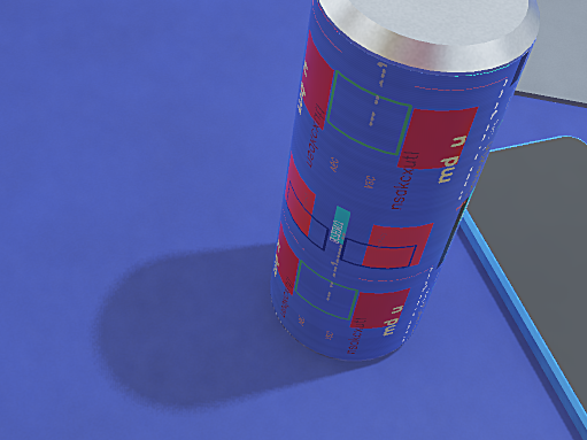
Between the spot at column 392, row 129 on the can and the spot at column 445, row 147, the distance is 1.4 centimeters.
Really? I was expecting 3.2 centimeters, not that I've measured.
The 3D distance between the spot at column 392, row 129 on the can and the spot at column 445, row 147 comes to 1.4 centimeters.
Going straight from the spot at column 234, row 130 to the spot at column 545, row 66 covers 15 centimeters.
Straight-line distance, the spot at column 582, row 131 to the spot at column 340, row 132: 19.7 centimeters.
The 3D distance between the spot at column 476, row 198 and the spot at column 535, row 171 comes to 3.1 centimeters.
